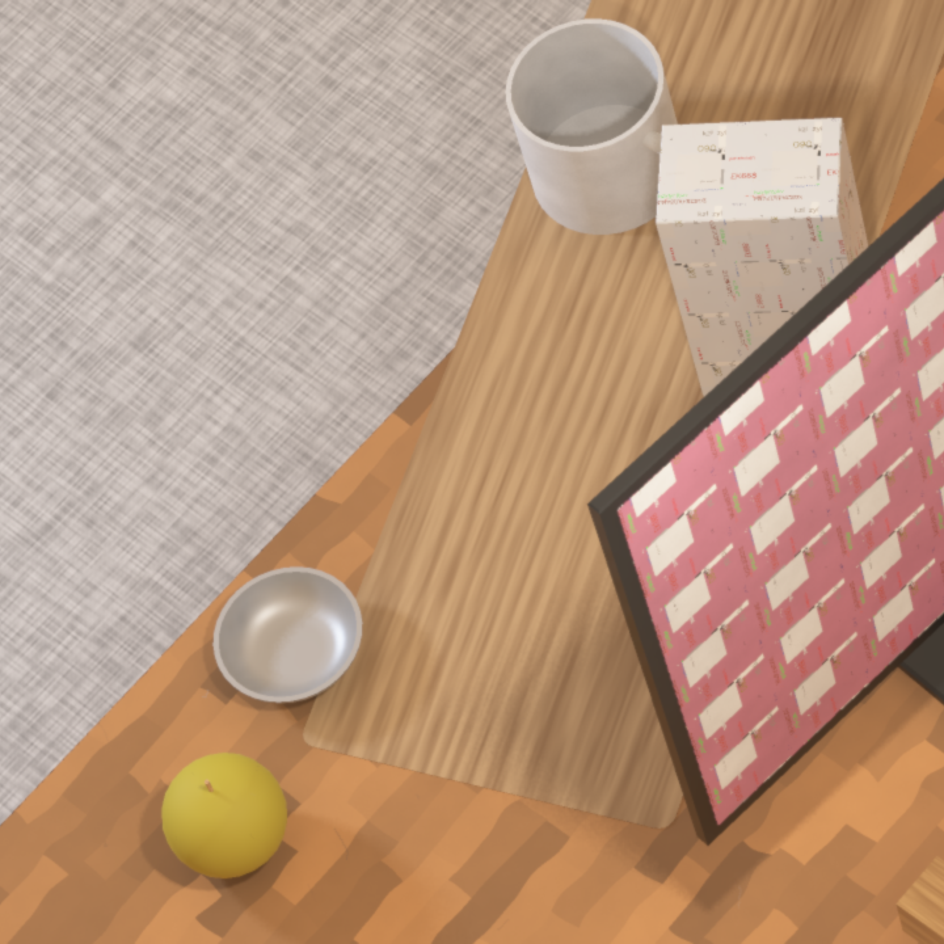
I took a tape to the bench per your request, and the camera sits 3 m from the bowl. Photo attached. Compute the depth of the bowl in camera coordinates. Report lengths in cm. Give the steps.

Depth ≈ 300.0 cm (your figure)
So the depth is 300.0 cm.
